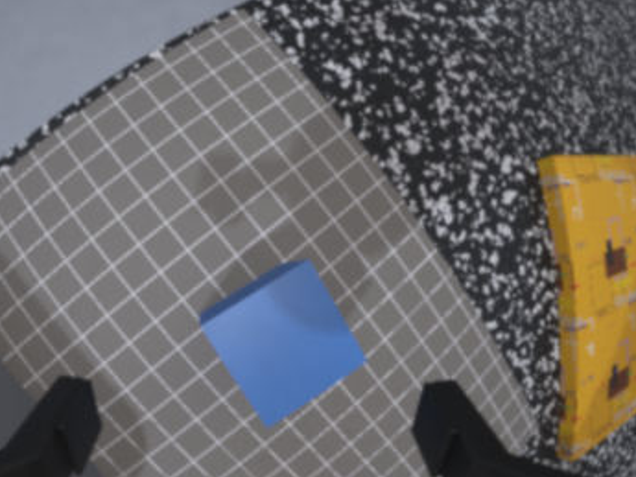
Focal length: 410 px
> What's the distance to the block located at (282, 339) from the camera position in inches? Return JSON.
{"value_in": 6.4}
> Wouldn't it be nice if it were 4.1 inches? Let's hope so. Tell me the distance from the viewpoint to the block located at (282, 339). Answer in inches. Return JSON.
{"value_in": 6.4}
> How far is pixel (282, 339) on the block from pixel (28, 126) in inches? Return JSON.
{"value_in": 35.5}
